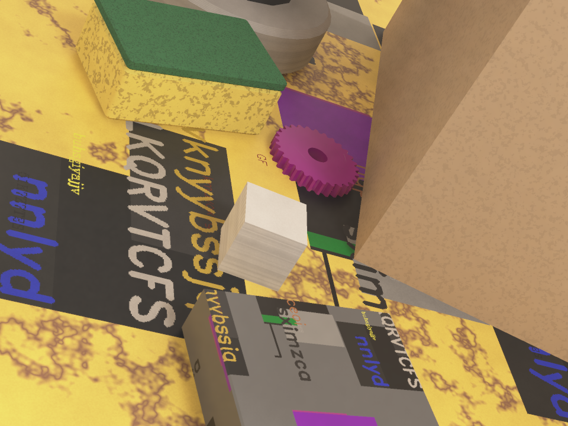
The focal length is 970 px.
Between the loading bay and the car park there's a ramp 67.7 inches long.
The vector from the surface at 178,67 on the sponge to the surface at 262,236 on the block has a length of 4.3 inches.
